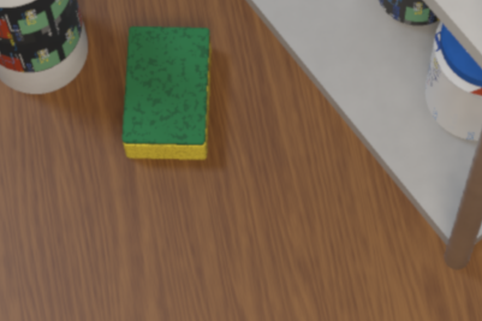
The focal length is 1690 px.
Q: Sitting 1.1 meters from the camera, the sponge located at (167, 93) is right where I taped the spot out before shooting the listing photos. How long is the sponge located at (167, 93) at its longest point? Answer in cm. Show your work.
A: Depth = 110.0 cm (your figure)
Edges: (164, 158), (169, 27)
Span in pixels = sqrt((169 - 164)^2 + (158 - 27)^2) = 131 px
Physical span = depth * span in pixels / focal length = 110.0 * 131 / 1690 = 8.5 cm
